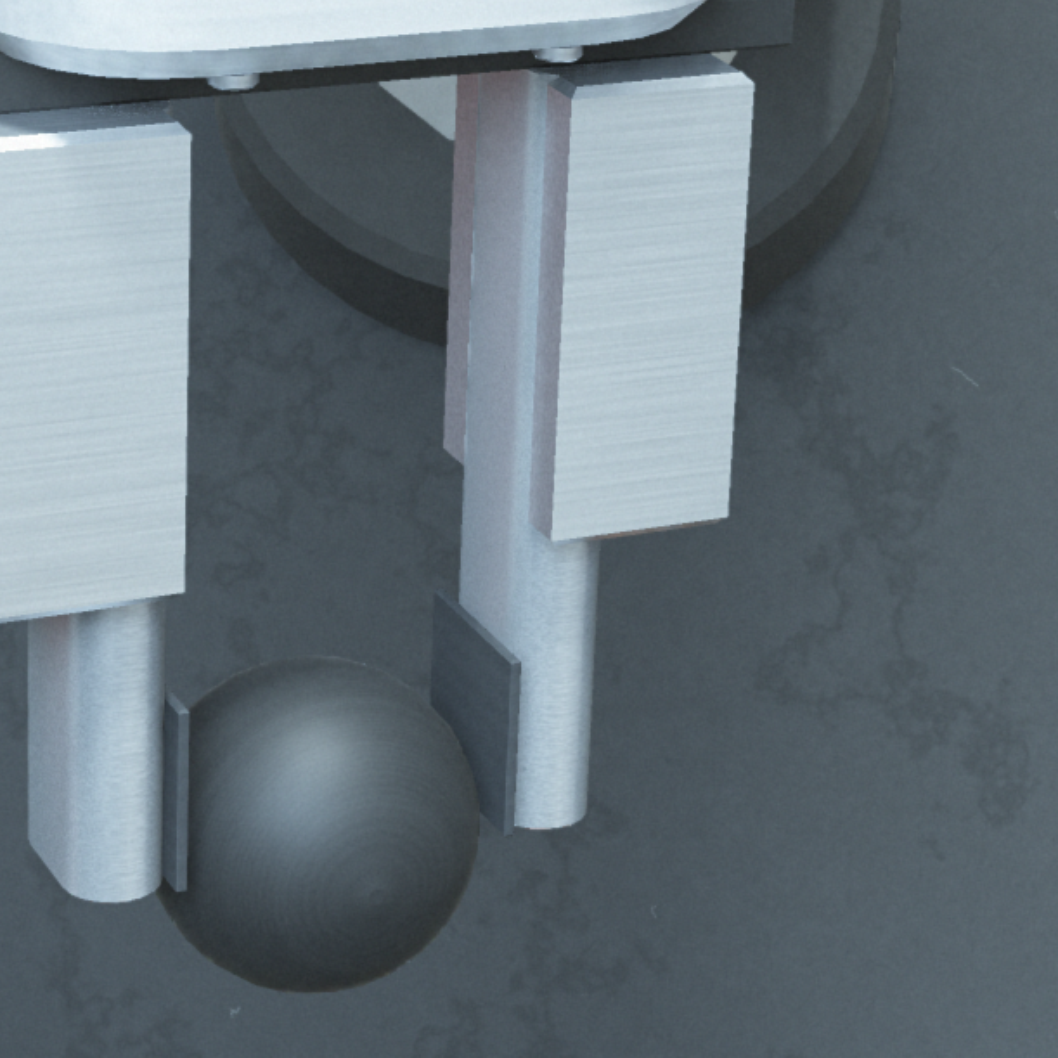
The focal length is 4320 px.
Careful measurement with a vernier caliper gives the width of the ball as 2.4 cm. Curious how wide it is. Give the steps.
Physical size = 2.4 cm (given)
No estimate is needed, so the answer is 2.4 cm.
